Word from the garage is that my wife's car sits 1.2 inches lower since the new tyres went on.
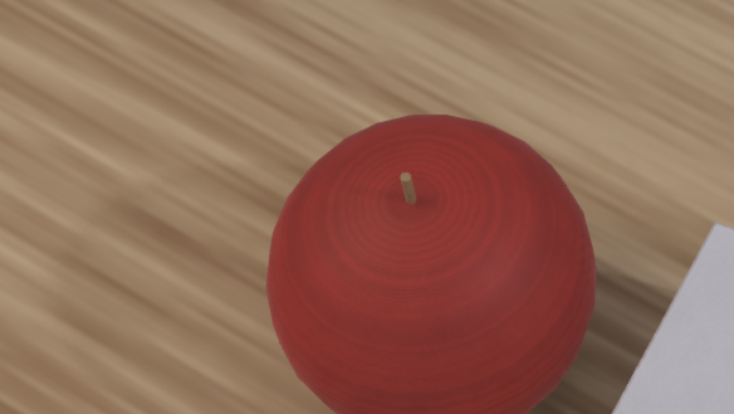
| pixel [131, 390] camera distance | 33.8 inches |
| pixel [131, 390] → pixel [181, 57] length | 3.9 inches |
